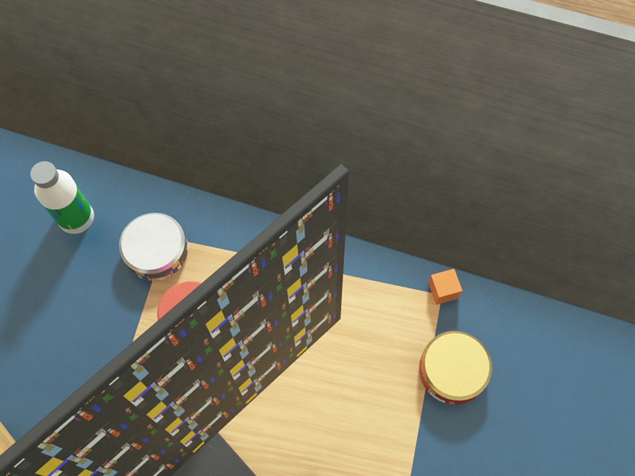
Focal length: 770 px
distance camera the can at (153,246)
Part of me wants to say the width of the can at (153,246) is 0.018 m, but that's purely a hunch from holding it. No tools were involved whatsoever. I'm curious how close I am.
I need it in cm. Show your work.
Actual size ≈ 8.4 cm
Edge pixels: (126, 264), (181, 228)
Size in pixels = √((181 - 126)² + (264 - 228)²) = 66 px
Distance = focal length × actual size / size in pixels = 770 × 8.4 / 66 = 98.0 cm
